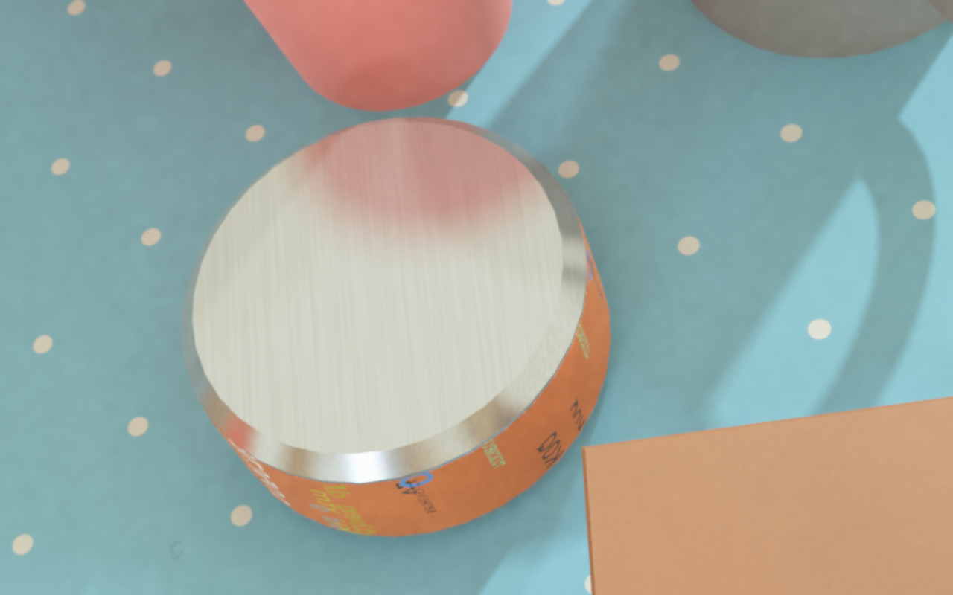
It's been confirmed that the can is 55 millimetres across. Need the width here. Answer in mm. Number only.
55
